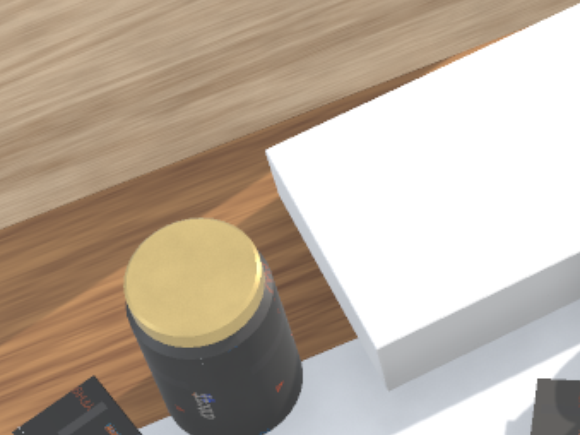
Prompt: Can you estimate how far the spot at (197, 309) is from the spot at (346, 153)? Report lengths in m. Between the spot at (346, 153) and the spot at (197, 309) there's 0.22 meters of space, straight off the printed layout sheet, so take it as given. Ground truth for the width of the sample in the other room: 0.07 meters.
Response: 0.22

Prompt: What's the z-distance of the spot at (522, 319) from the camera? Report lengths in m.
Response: 1.69

